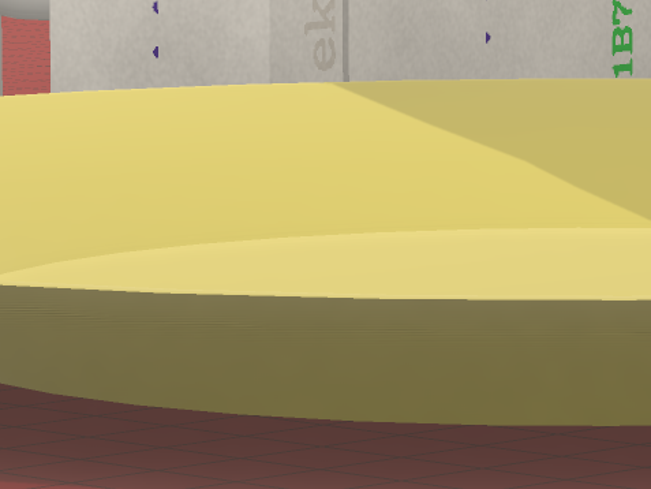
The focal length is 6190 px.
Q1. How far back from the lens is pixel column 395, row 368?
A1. About 55.6 centimetres

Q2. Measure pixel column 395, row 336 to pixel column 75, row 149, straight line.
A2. About 16.2 centimetres

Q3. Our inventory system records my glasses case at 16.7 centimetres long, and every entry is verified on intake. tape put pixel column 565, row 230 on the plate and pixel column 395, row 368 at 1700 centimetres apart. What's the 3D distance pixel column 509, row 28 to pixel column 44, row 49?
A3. About 23.6 centimetres

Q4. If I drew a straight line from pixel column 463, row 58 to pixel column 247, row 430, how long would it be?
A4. About 22.6 centimetres

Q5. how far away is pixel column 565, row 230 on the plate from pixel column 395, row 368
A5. I think there's been a mix-up: it looks like 14.1 centimetres, not 1700 centimetres.

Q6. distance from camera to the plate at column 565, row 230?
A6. About 69.5 centimetres

